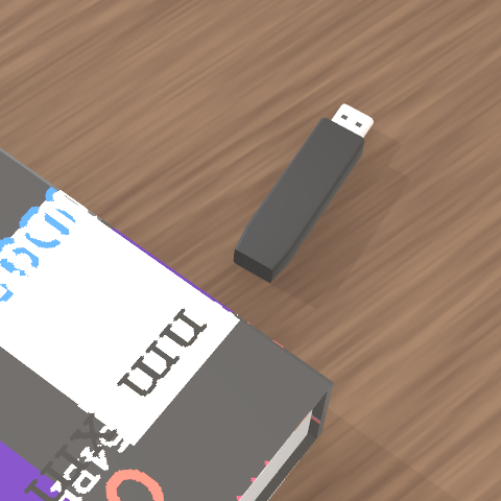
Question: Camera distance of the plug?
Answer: 13.9 inches

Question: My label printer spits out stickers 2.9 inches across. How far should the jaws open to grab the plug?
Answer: 0.5 inches

